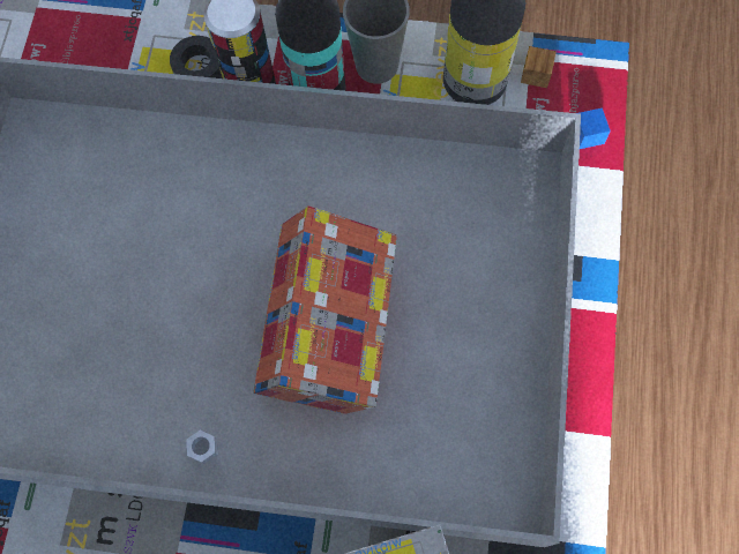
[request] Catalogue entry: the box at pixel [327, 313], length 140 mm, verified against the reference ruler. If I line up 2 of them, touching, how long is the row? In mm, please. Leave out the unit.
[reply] 280
